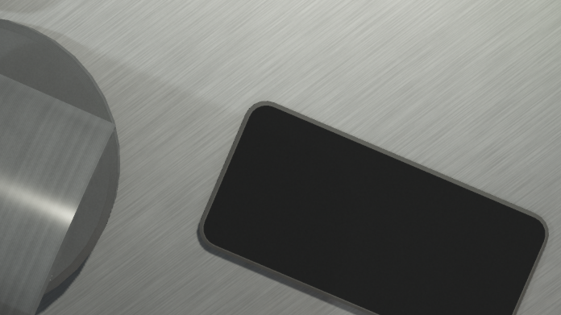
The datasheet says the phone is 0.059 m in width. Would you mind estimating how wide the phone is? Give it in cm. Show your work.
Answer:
Real size ~ 5.9 cm (your figure)
There's nothing to calculate: the width is 5.9 cm.
